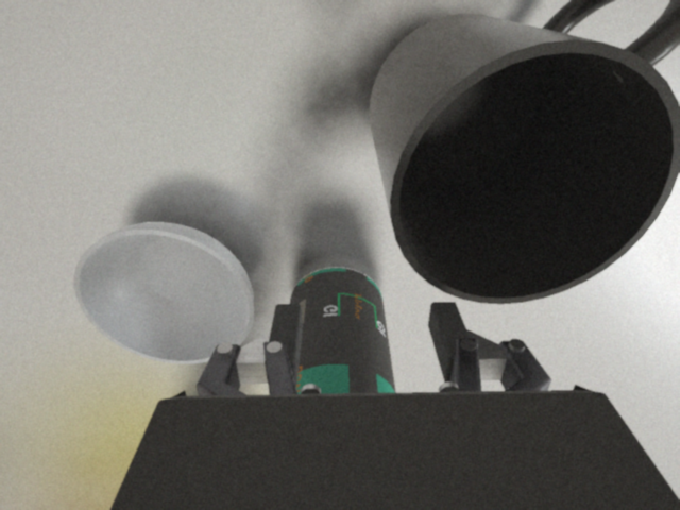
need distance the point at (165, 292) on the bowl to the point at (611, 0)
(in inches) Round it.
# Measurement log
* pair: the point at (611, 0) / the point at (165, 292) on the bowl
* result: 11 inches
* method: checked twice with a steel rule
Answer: 11 inches
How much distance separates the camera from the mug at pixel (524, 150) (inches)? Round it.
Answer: 8 inches
